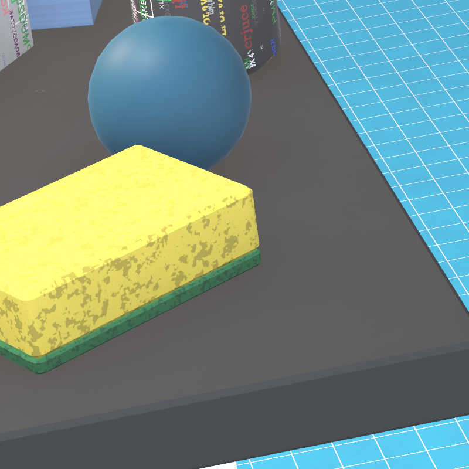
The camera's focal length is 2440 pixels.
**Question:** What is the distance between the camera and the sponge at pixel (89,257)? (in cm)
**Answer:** 87.8 centimetres.

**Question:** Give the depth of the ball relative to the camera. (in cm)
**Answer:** 96.3 centimetres.

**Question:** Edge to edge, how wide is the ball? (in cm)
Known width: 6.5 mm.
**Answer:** It looks closer to 6.5 centimetres, so I'd double-check that 6.5 mm.

